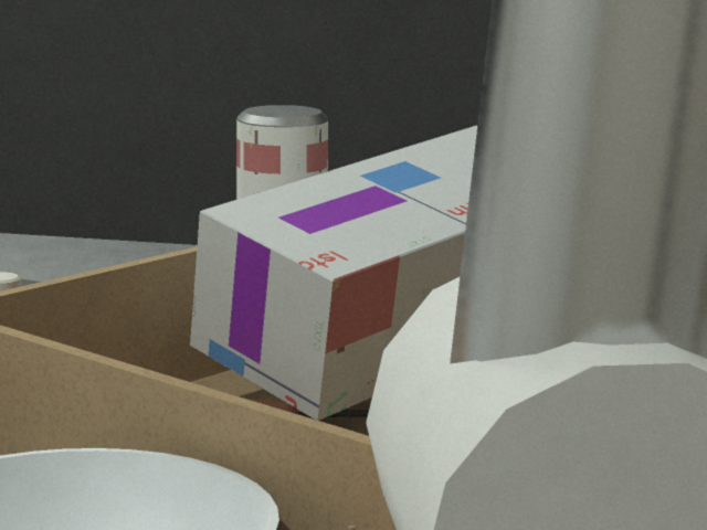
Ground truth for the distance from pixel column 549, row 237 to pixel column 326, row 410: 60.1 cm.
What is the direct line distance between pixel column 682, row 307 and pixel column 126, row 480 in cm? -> 47.4 cm.
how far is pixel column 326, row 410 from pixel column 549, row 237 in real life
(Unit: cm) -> 60.1 cm.
